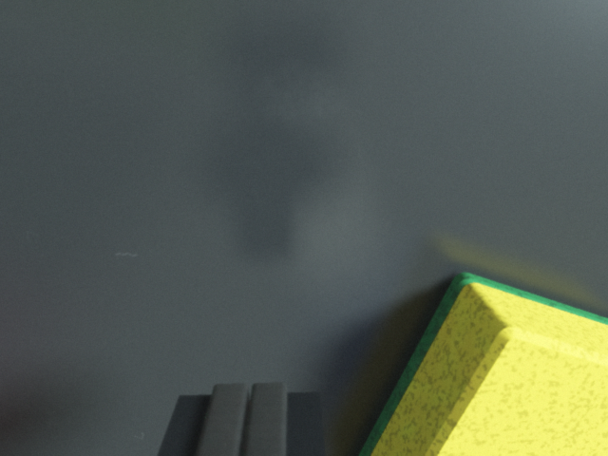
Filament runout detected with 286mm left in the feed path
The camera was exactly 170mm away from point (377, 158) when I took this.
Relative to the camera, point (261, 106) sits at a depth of 161mm.
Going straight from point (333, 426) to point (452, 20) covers 190mm.
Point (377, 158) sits 170mm from the camera.
